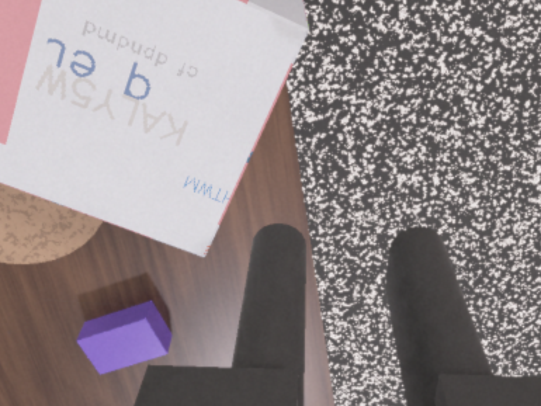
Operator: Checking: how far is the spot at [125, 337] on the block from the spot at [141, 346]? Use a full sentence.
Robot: The segment joining the spot at [125, 337] on the block and the spot at [141, 346] has a length of 0.3 inches.
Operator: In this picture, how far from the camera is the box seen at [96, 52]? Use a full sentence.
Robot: The box seen at [96, 52] sits 5.8 inches from the camera.
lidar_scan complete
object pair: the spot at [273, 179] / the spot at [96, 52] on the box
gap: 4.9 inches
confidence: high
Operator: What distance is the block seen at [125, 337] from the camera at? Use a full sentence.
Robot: The block seen at [125, 337] has a depth from the camera of 11.2 inches.
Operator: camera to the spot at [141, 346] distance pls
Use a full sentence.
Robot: The spot at [141, 346] is at a depth of 11.3 inches.
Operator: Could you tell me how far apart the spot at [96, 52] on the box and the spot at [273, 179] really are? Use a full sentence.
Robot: The 3D distance between the spot at [96, 52] on the box and the spot at [273, 179] comes to 4.9 inches.
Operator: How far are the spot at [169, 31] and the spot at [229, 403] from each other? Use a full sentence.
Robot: A string stretched from the spot at [169, 31] to the spot at [229, 403] would measure 3.7 inches.
